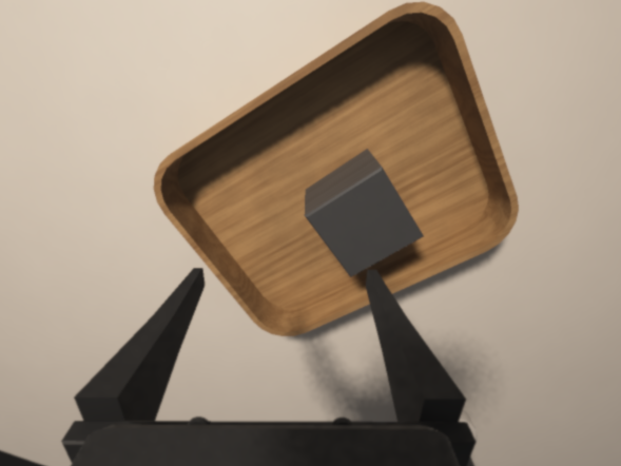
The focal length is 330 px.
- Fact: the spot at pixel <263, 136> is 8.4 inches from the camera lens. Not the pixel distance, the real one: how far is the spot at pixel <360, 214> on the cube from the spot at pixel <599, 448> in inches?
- I get 16.1 inches.
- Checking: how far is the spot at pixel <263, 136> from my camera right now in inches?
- The stated value is 8.4 inches.
